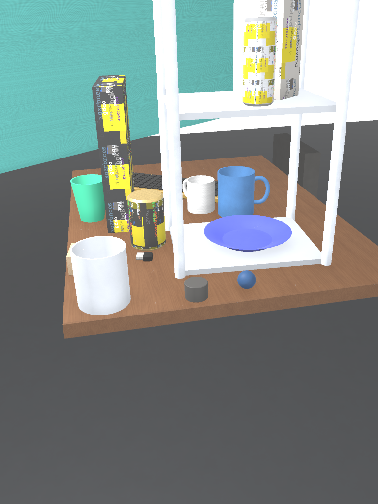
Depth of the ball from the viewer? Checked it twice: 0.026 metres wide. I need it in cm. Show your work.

Actual size = 2.6 cm (from the question)
Edges: (240, 273), (252, 286)
Apparent size = sqrt((252 - 240)**2 + (286 - 273)**2) = 18 px
Focal length ~ 490 px
Distance from the camera = focal length * actual size / apparent size = 490 * 2.6 / 18 = 70.8 cm
